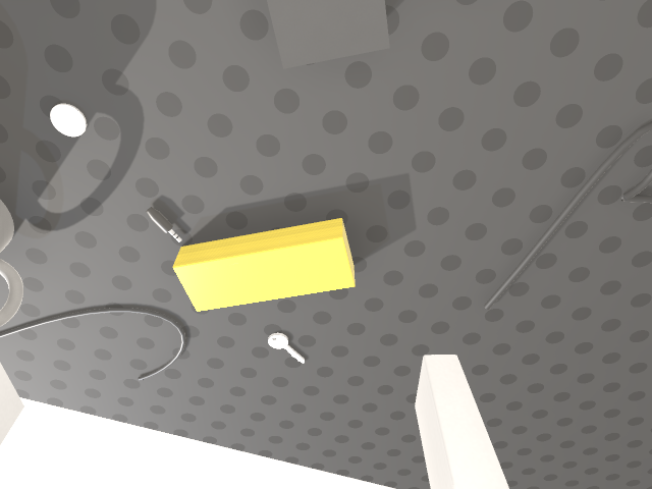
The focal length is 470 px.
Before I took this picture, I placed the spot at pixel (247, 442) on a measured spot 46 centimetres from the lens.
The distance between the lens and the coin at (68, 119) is 26 centimetres.
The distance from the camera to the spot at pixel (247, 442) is 46 centimetres.
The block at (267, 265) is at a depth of 29.5 centimetres.
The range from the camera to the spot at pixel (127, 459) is 171 centimetres.
